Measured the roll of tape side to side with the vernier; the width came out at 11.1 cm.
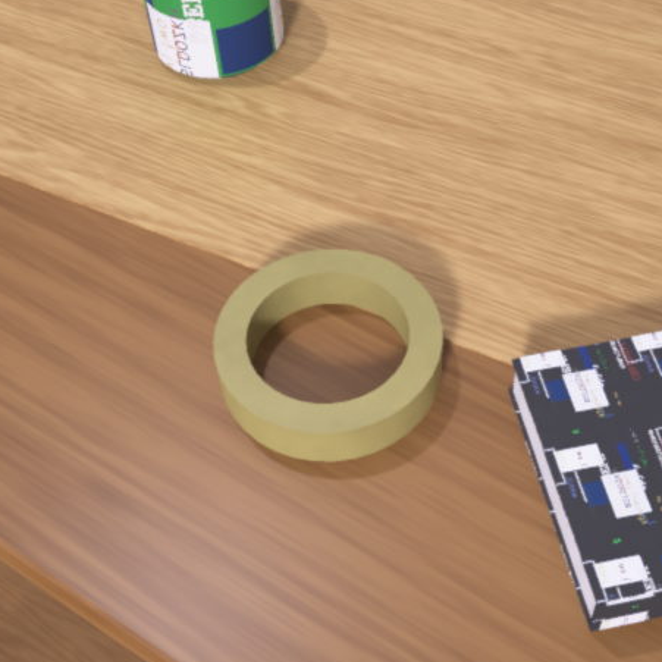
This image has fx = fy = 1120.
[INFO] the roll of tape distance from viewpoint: 52.2 cm
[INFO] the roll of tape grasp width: 11.1 cm
